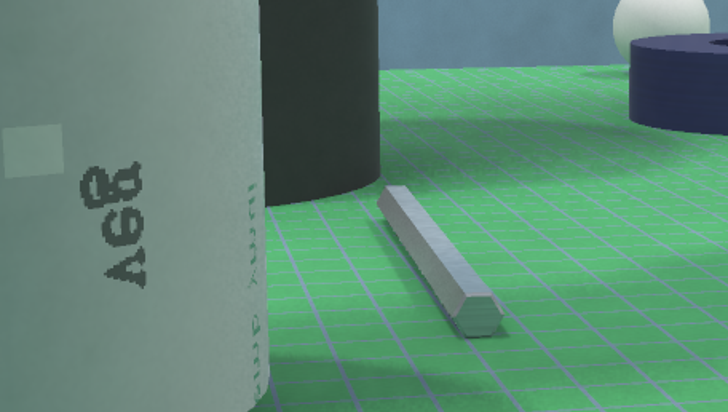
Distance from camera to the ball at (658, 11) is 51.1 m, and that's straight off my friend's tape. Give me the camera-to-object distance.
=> It looks closer to 51.1 centimetres, so I'd double-check that 51.1 m.
